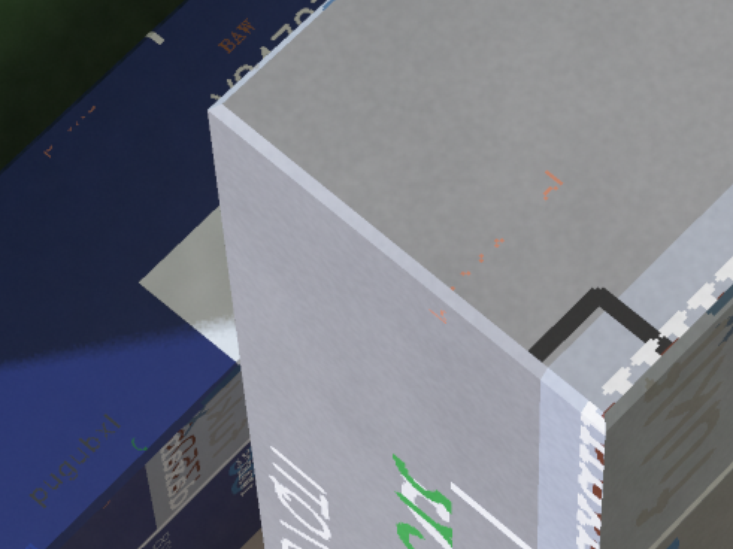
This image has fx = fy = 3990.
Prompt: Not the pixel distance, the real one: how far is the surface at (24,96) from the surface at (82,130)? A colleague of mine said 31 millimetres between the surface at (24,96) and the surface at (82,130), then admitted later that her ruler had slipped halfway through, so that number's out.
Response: About 30 millimetres.

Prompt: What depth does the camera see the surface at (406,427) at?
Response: About 315 millimetres from the camera.

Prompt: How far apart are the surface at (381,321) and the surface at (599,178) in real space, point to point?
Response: They're about 21 millimetres apart.

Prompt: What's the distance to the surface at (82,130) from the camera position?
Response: That's 451 millimetres.

